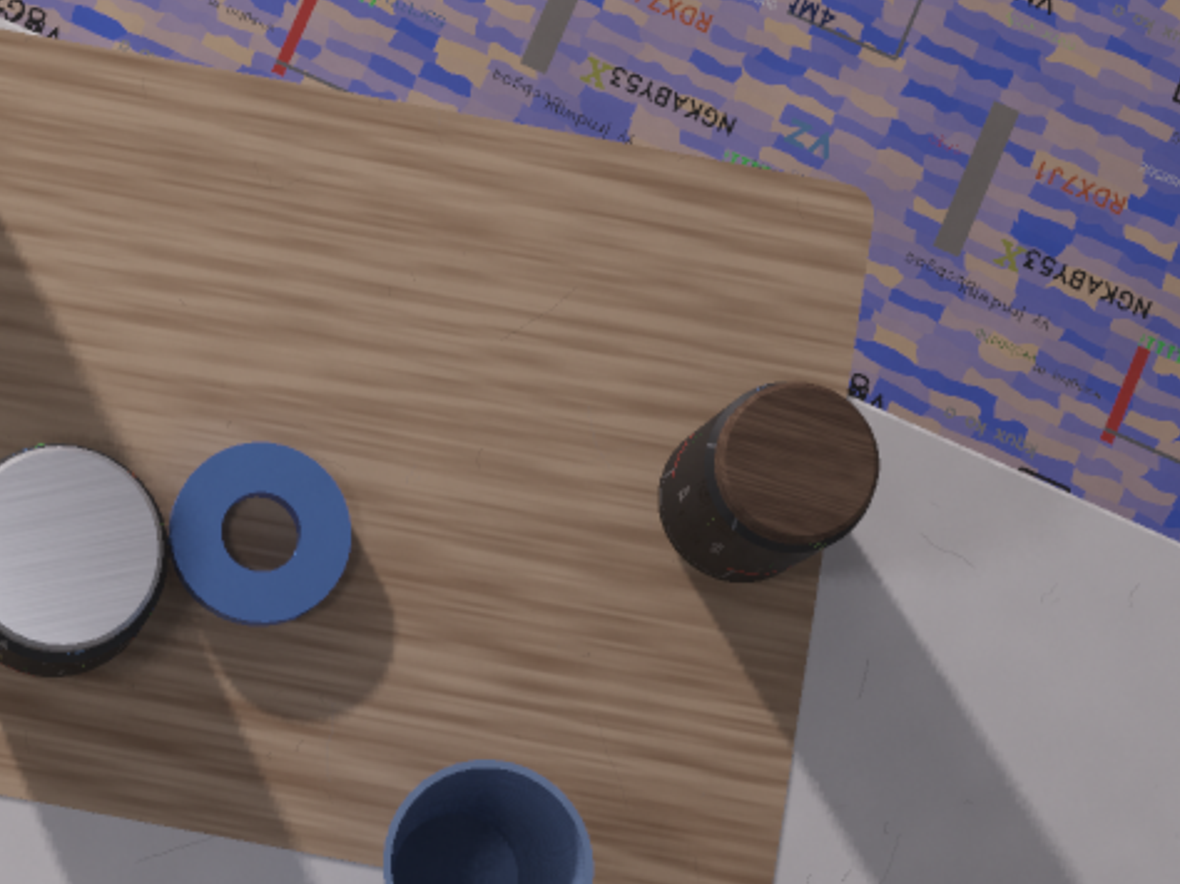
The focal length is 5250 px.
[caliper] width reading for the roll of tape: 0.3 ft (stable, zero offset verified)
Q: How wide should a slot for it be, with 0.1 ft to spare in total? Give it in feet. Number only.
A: 0.4
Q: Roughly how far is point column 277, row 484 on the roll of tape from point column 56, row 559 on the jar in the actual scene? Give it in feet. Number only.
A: 0.5
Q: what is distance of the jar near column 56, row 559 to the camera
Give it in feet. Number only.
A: 8.5
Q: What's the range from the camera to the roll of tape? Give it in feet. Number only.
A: 8.8
